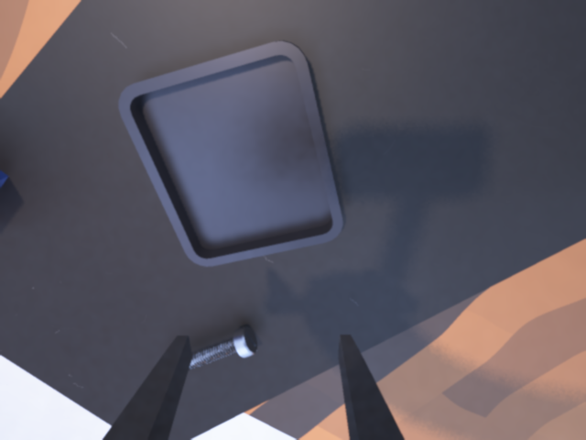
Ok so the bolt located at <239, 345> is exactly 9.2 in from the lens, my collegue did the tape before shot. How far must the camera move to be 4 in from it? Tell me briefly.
That comes to 5.2 in.
